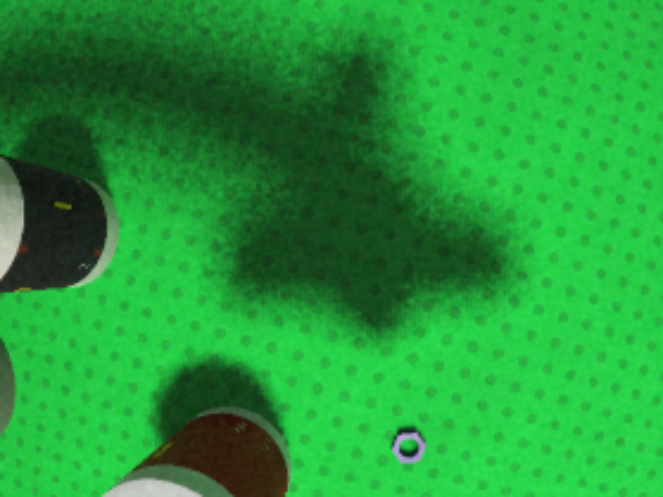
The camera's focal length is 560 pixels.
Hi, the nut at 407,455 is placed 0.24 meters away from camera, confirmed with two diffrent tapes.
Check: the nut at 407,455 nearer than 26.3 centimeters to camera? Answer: Yes
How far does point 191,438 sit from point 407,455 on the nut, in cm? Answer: Approx. 10 centimeters
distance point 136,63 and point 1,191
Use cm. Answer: Approx. 12 centimeters
